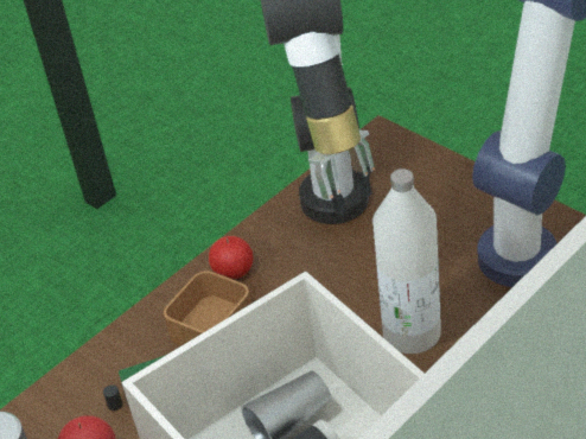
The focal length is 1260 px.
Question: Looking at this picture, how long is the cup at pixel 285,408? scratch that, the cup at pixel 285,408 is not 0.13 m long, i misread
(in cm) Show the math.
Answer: Depth ~ 177.1 cm
Edges: (252, 432), (320, 377)
Size in the image = sqrt((320 - 252)**2 + (432 - 377)**2) = 87 px
Physical size = depth * size in the image / focal length = 177.1 * 87 / 1260 = 12.2 cm
